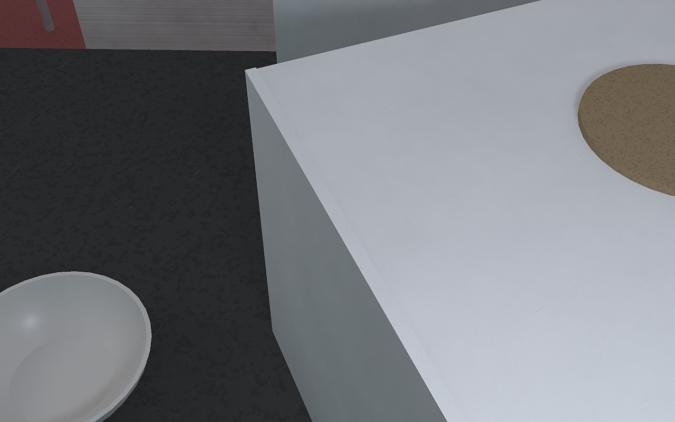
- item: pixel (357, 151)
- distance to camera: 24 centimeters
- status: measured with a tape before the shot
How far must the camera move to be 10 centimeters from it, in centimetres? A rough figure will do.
Going by the figure you gave, it's 14 centimeters.

